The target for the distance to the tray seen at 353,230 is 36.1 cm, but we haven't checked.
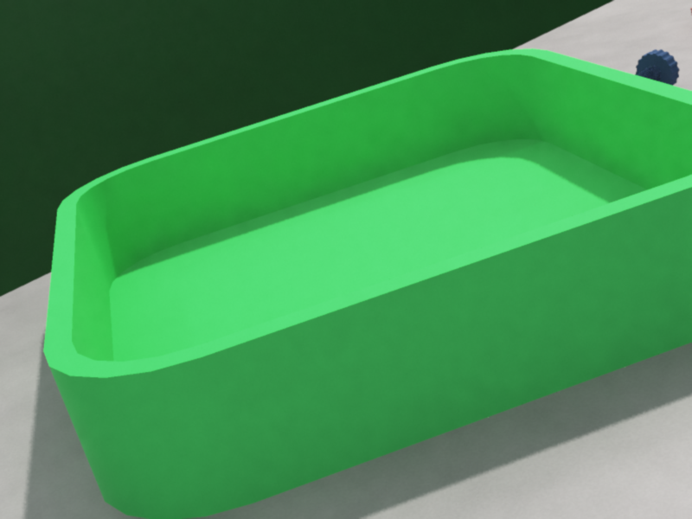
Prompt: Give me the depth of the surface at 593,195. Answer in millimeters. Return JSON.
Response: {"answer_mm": 395}

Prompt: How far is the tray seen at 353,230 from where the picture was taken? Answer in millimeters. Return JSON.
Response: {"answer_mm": 431}

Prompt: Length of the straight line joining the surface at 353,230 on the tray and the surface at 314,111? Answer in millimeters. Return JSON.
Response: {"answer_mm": 70}

